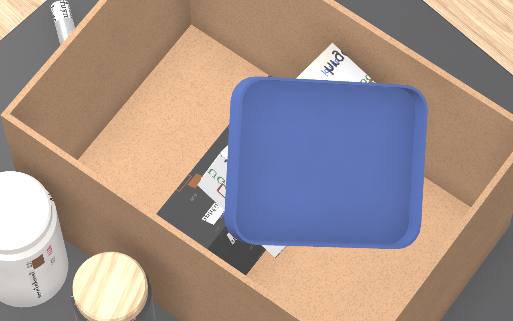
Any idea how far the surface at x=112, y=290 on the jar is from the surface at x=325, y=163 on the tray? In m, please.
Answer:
0.22 metres
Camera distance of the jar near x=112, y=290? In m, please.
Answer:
1.79 metres
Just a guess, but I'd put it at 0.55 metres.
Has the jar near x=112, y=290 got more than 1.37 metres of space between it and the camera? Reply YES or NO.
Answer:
YES
